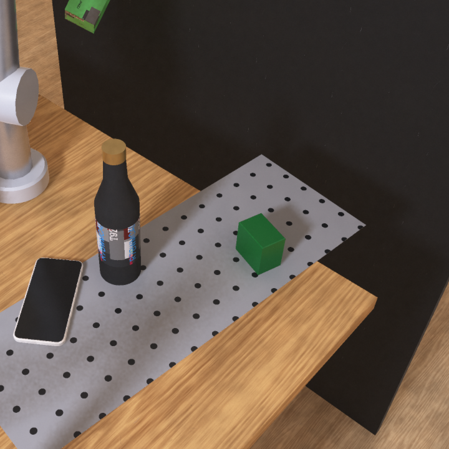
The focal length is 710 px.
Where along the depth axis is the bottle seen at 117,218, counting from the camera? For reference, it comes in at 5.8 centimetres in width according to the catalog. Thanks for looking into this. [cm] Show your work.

Physical size = 5.8 cm (as stated)
Endpoints: (95, 212), (139, 211)
Size in the image = √((139 - 95)² + (212 - 211)²) = 44 px
Depth = focal length · physical size / size in the image = 710 · 5.8 / 44 = 93.6 cm
